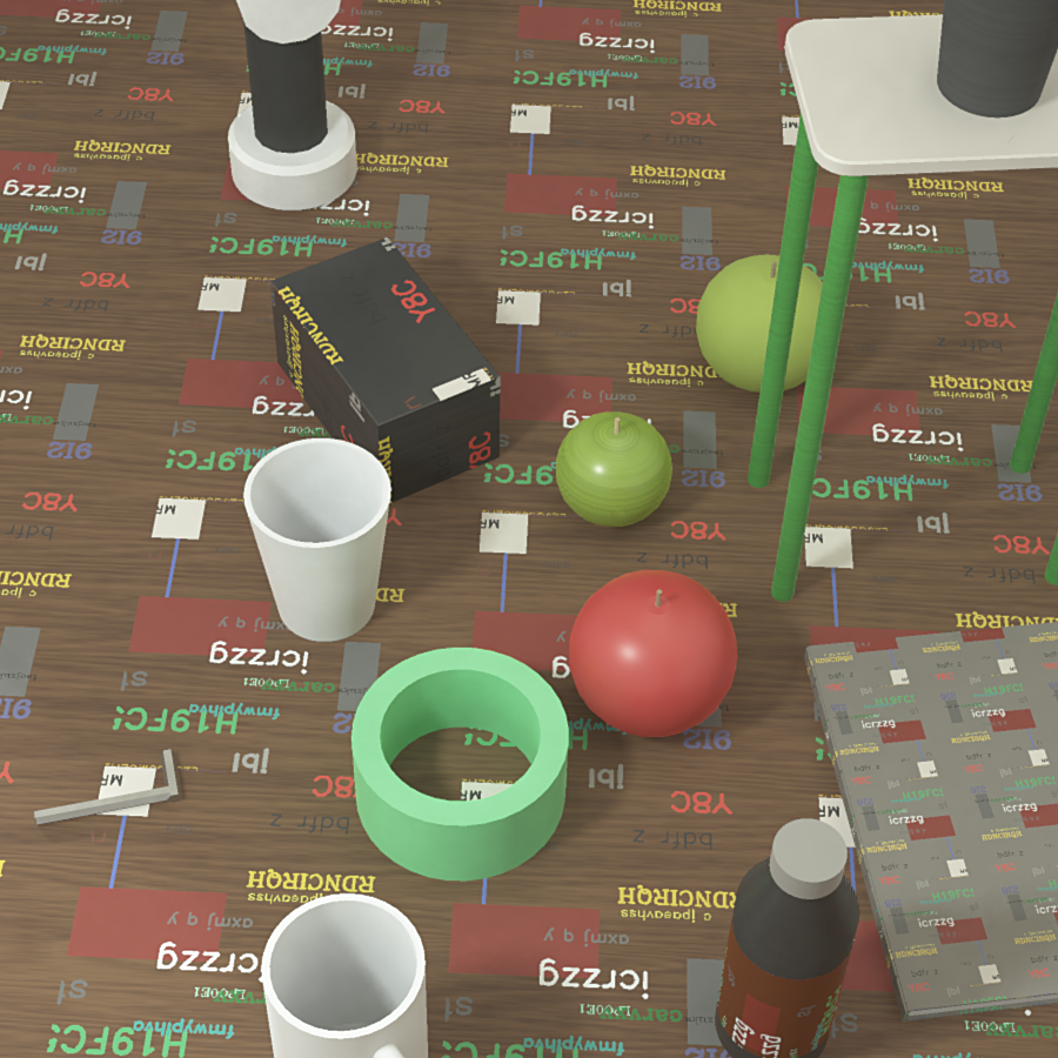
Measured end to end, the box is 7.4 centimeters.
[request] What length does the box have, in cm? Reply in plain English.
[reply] The answer is 7.4 centimeters.
